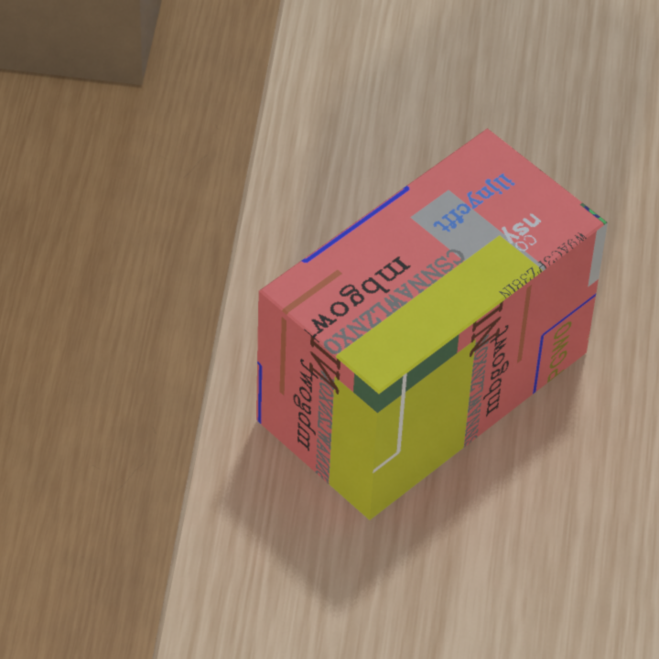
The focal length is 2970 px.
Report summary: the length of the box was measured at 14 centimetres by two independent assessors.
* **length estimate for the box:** 14 centimetres.
